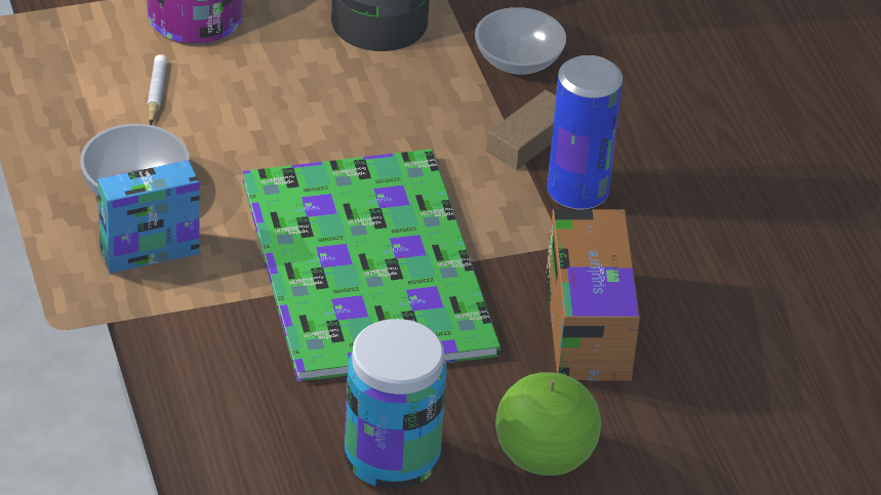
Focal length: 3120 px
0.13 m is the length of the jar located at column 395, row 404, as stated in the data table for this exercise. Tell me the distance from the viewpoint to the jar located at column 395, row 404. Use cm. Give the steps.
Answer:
Real span = 13.0 cm, as given
Endpoints: (391, 488), (399, 319)
Span in pixels = sqrt((399 - 391)^2 + (488 - 319)^2) = 169 px
Distance = focal length * real span / span in pixels = 3120 * 13.0 / 169 = 240.0 cm
